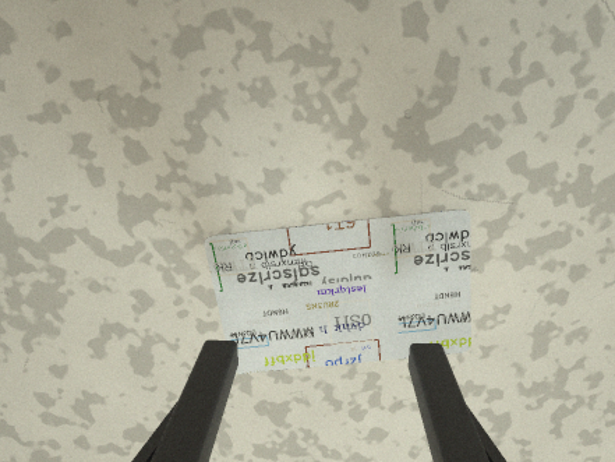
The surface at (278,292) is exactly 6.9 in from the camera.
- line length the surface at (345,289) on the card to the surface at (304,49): 3.3 in
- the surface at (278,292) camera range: 6.9 in
